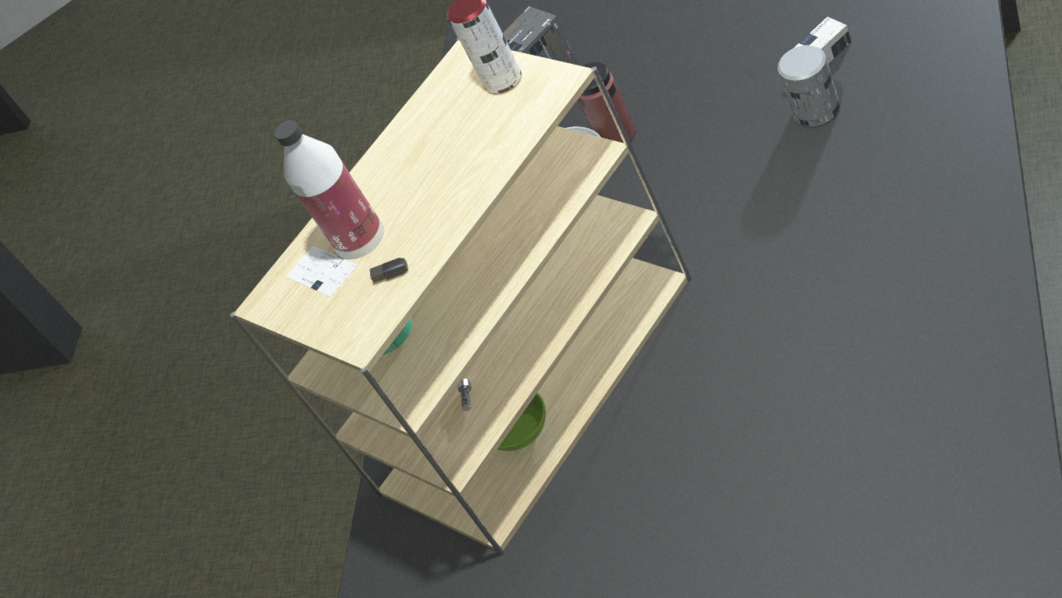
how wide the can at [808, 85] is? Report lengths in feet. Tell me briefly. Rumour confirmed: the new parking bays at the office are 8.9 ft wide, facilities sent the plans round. Around 0.2 ft, I'd say.
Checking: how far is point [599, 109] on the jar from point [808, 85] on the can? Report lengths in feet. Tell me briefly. Around 1.1 ft.
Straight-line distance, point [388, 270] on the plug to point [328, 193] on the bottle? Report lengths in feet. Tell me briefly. approx 0.4 ft
